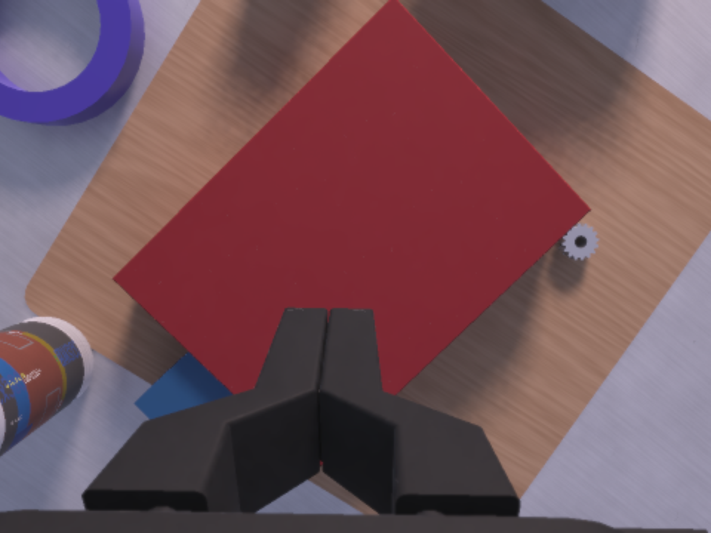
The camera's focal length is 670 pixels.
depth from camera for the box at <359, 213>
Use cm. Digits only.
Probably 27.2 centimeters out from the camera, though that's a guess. 35.3
